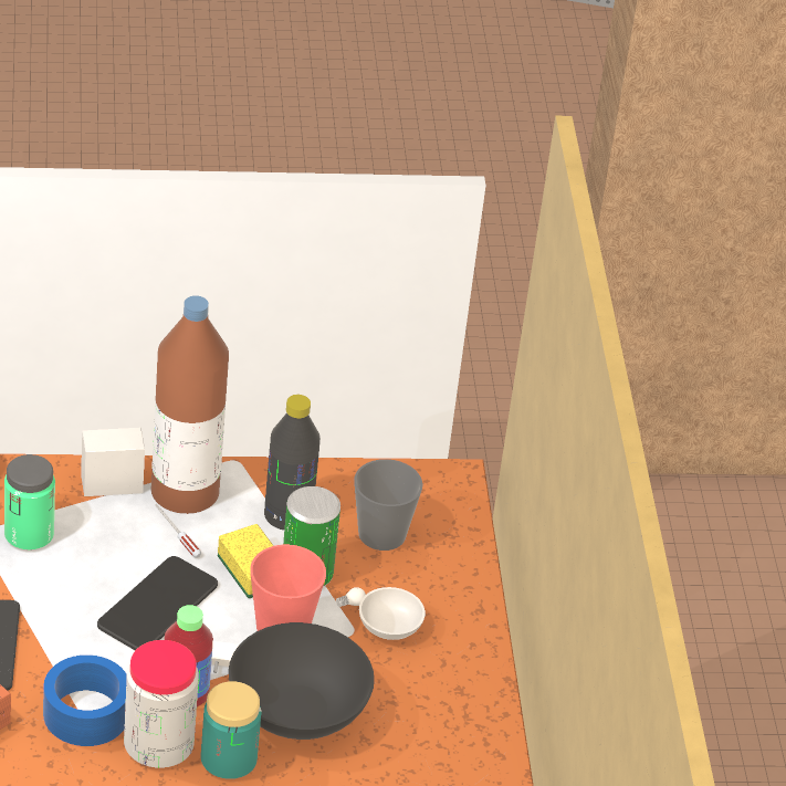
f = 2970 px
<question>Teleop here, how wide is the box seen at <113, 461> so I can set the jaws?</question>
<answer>0.08 m</answer>
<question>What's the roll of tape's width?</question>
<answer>0.1 m</answer>
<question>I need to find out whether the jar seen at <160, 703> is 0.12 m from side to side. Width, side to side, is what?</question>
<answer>0.08 m</answer>
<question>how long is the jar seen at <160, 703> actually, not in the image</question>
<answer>0.15 m</answer>
